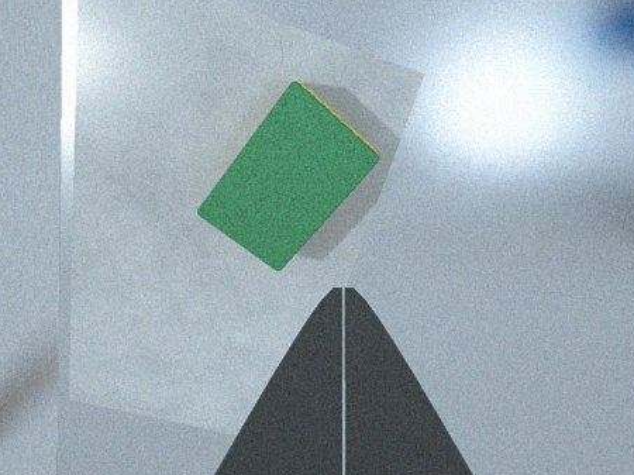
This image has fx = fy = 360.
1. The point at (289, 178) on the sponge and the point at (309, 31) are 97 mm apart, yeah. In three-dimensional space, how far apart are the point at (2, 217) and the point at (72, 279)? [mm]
1299 mm
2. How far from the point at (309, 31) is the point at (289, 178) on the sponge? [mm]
97 mm
